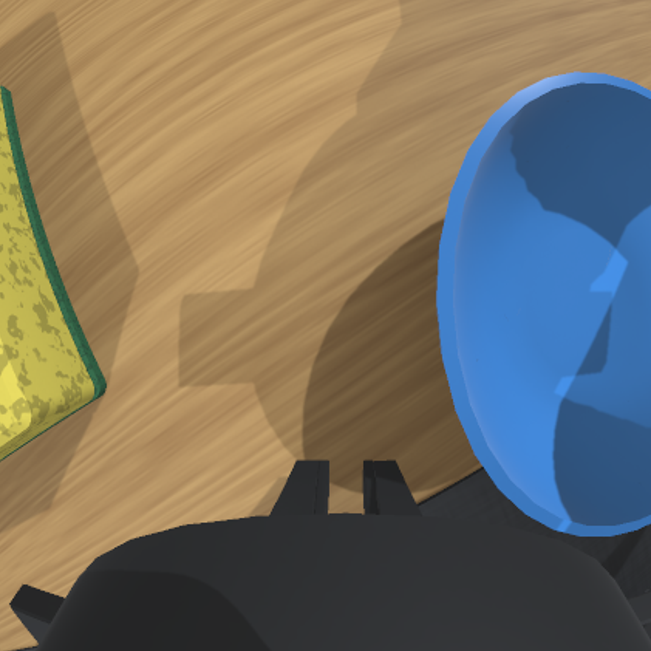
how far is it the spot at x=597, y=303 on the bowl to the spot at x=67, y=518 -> 17.5 centimetres
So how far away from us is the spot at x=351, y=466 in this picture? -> 10.4 centimetres
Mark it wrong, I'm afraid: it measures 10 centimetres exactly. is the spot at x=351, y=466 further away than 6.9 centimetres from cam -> Yes
